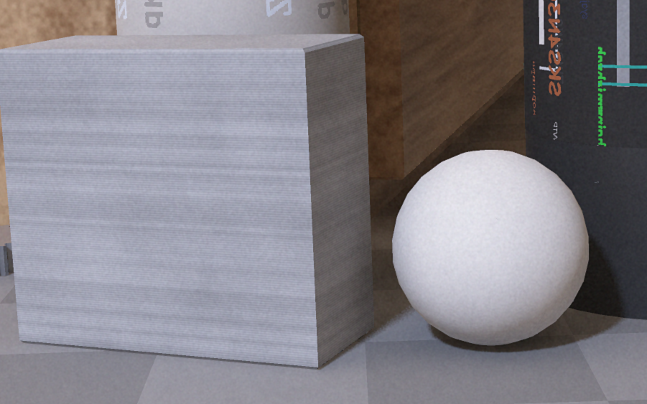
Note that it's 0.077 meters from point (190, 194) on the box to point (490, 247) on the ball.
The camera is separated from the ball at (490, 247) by 0.381 meters.
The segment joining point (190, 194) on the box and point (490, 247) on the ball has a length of 0.077 meters.
